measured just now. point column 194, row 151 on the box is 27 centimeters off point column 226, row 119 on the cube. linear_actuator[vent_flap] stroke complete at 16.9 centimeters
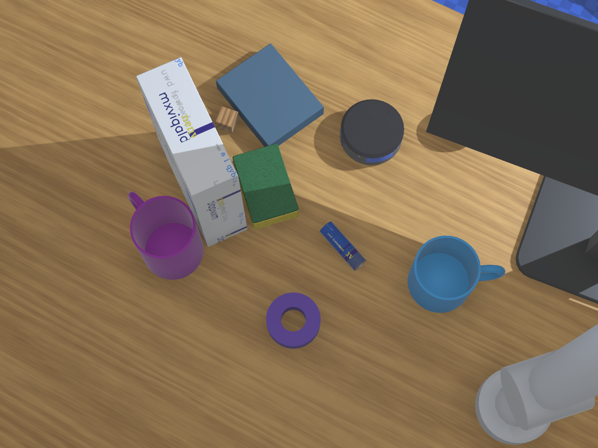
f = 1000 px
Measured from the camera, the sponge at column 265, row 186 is 156.1 centimeters away.
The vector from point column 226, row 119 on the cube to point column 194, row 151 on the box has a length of 27 centimeters.
